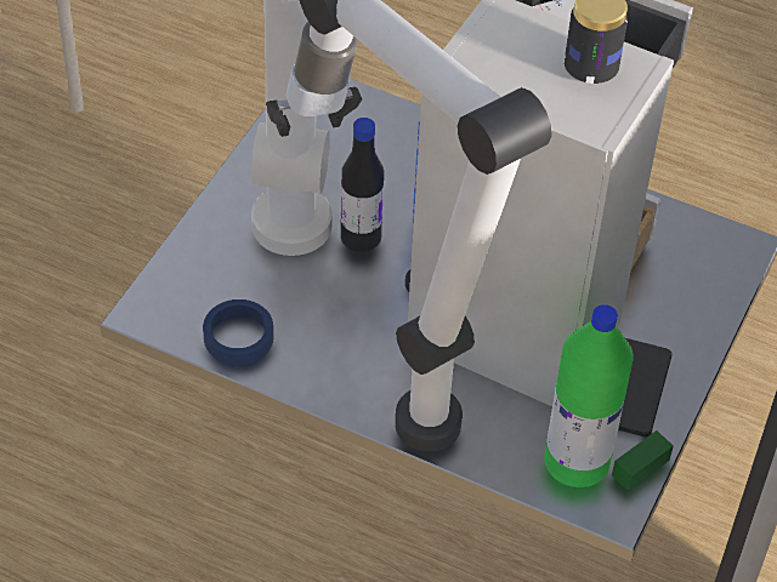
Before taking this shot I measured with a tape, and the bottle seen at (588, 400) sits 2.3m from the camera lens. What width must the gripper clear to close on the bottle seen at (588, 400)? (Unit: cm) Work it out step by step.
Distance from the camera ≈ 230.0 cm, as given
Edge pixels: (555, 389), (623, 401)
Apparent size = √((623 − 555)² + (401 − 389)²) = 69 px
Focal length ≈ 1870 px
True size = distance from the camera × apparent size / focal length = 230.0 × 69 / 1870 = 8.5 cm
